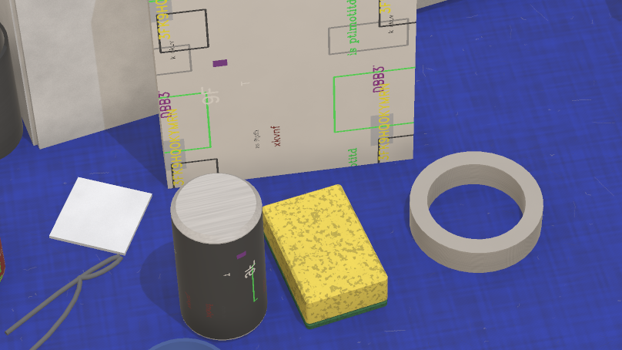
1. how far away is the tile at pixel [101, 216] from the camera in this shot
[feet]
The camera is 5.5 feet from the tile at pixel [101, 216].
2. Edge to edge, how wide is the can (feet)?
Looks like 0.2 feet.
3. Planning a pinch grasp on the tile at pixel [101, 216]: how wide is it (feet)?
roughly 0.2 feet
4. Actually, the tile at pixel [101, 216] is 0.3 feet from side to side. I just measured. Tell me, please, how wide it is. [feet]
0.3 feet, as you mentioned.
